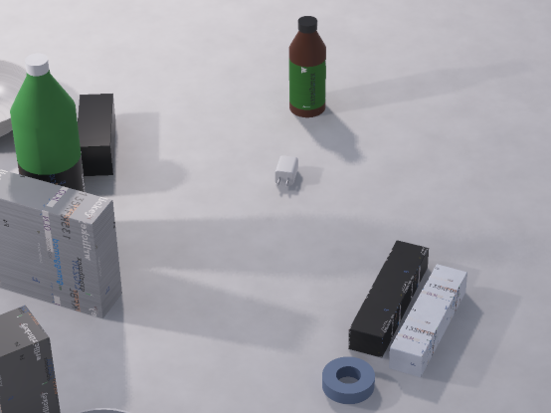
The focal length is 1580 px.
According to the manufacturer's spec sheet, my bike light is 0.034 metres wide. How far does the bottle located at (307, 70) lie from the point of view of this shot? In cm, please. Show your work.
Physical span ≈ 5.5 cm
Endpoints: (289, 66), (325, 66)
Span in pixels = 325 - 289 = 36 px
Distance from the camera = focal length × physical span / span in pixels = 1580 × 5.5 / 36 = 241.4 cm
